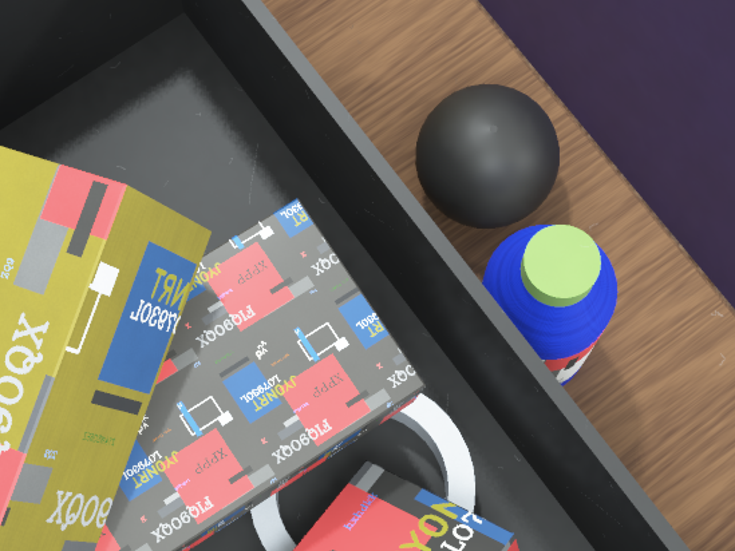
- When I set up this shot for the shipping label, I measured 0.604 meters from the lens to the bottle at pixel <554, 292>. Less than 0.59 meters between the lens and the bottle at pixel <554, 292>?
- No.
